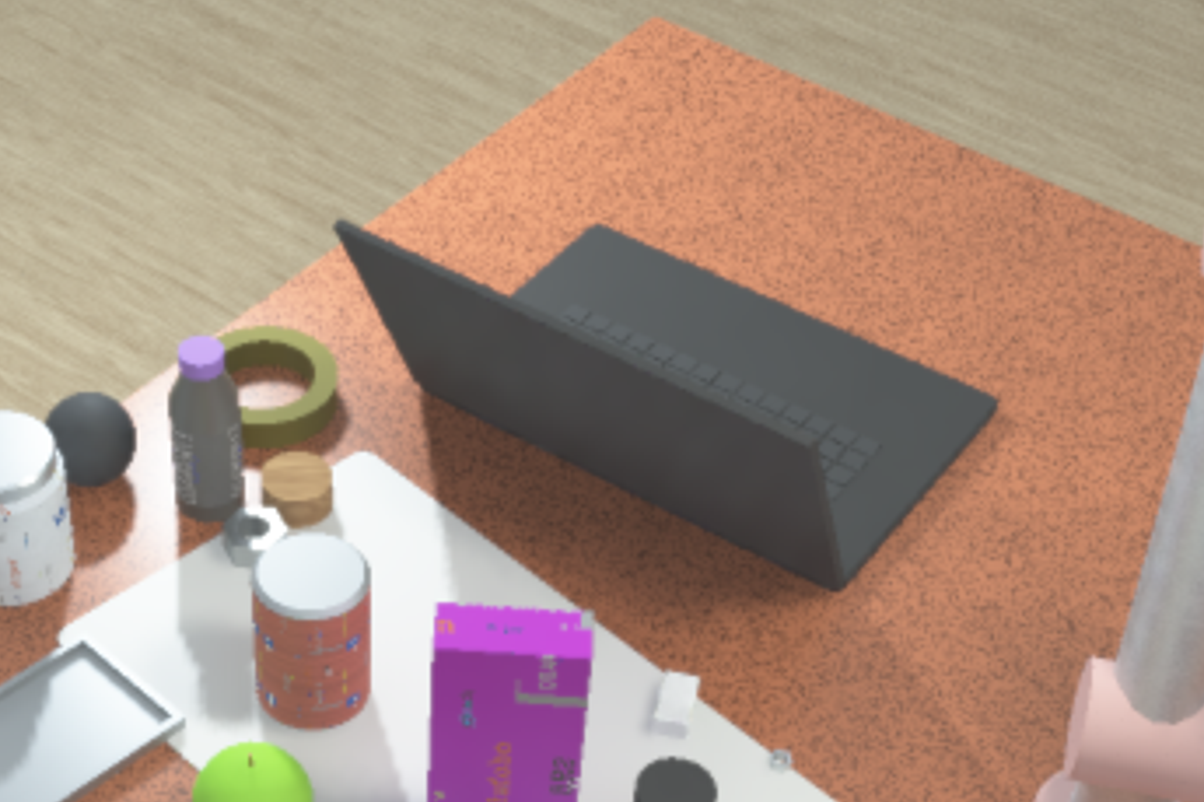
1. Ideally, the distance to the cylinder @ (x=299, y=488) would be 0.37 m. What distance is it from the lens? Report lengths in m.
roughly 1.6 m
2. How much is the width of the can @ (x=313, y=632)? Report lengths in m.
roughly 0.07 m
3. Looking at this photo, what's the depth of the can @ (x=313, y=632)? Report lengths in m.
roughly 1.41 m
